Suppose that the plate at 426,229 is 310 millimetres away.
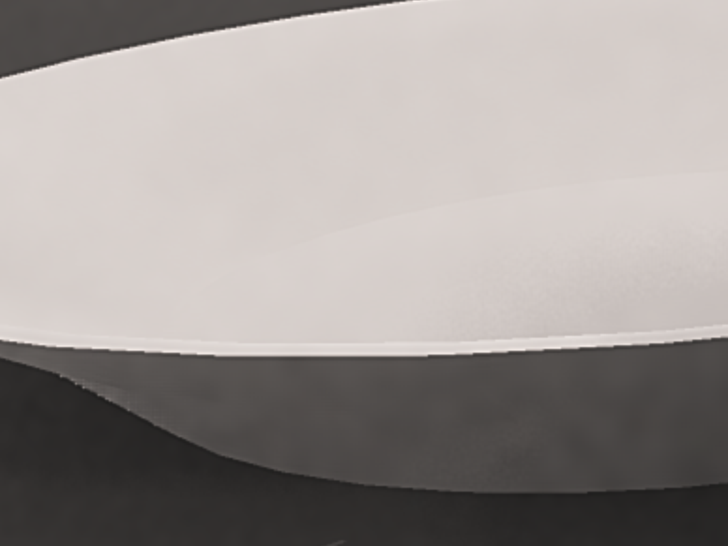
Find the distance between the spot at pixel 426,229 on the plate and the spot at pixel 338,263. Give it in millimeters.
15 millimetres
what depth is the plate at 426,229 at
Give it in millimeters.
Based on your figure, 310 millimetres.
